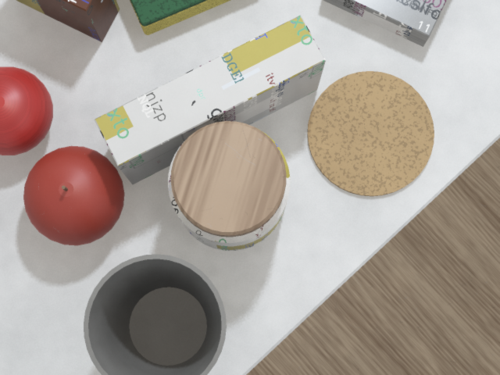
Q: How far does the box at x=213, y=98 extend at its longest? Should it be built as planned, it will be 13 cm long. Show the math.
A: Depth ≈ 67.5 cm
Edge pixels: (111, 152), (318, 47)
Apparent span = √((318 − 111)² + (152 − 47)²) = 232 px
Focal length ≈ 1020 px
Actual span = depth × apparent span ÷ focal length = 67.5 × 232 ÷ 1020 = 15.4 cm
